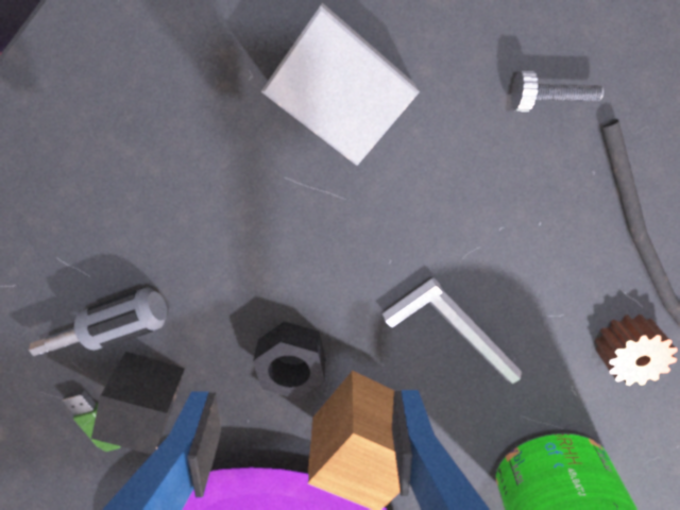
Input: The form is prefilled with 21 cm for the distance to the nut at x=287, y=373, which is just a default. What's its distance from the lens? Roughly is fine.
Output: 26 cm.
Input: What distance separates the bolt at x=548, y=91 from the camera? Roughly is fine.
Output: 19 cm.
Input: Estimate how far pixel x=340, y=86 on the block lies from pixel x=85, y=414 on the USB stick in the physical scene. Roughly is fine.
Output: 22 cm.
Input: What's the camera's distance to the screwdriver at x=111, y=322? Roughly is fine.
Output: 23 cm.
